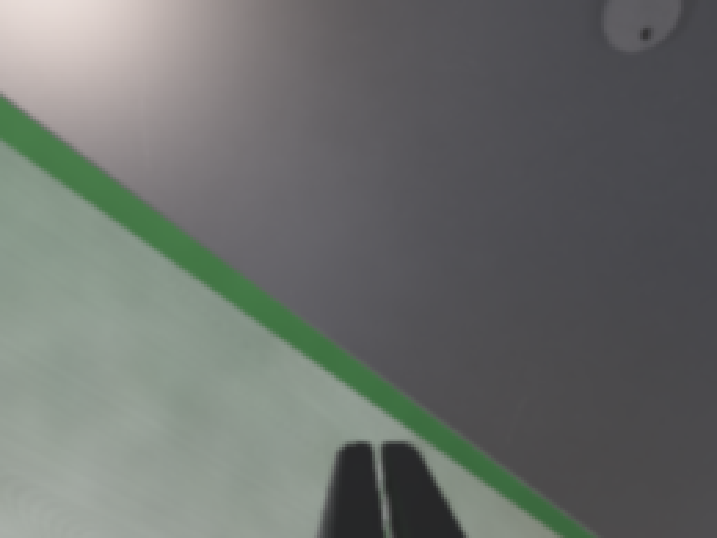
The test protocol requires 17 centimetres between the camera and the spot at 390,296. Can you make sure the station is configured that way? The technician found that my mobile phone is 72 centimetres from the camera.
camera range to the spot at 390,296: 23 centimetres
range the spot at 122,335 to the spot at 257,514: 27 centimetres
